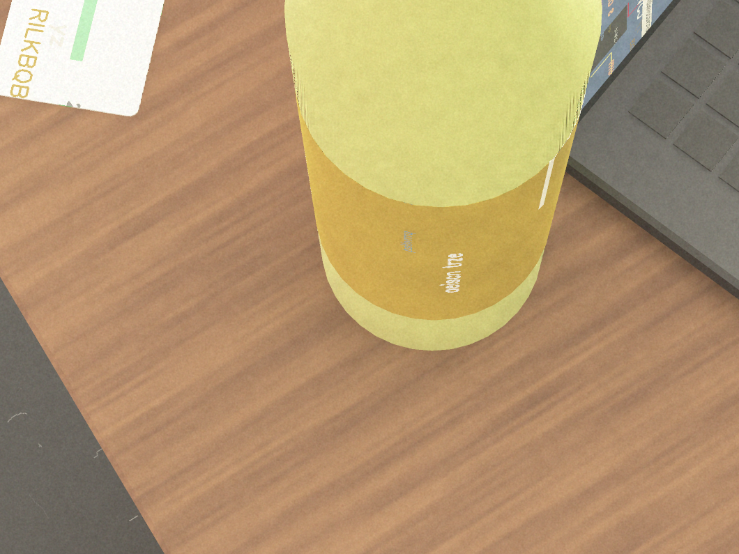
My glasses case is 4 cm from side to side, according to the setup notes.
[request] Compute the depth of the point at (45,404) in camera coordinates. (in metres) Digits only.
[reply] 1.447
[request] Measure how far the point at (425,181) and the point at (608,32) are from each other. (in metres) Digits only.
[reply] 0.162
